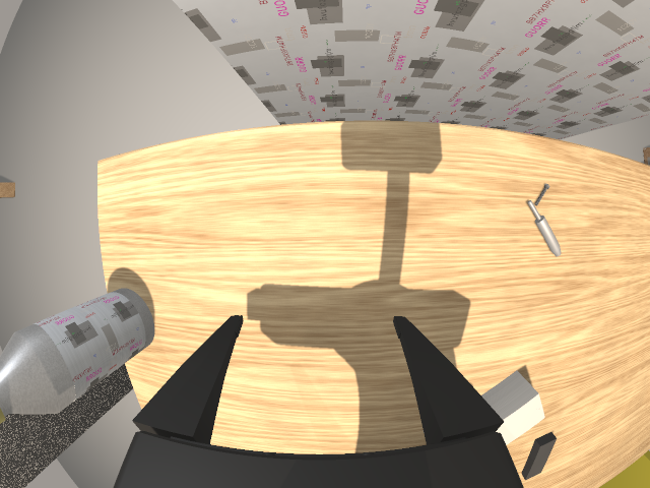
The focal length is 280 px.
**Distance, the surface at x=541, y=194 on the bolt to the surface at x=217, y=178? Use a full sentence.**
The surface at x=541, y=194 on the bolt and the surface at x=217, y=178 are 10.1 in apart.

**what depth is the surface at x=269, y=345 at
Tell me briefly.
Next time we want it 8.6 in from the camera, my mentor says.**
The surface at x=269, y=345 is at a depth of 8.2 in.

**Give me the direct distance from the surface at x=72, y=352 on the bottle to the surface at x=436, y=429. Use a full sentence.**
Taking depth into account, the surface at x=72, y=352 on the bottle and the surface at x=436, y=429 are 8.5 in apart.

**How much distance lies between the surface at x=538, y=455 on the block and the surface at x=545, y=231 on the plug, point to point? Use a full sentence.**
Measured point to point, the surface at x=538, y=455 on the block and the surface at x=545, y=231 on the plug are 11.1 in apart.

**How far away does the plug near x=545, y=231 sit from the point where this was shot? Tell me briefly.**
The camera depth at the plug near x=545, y=231 is 6.8 in.

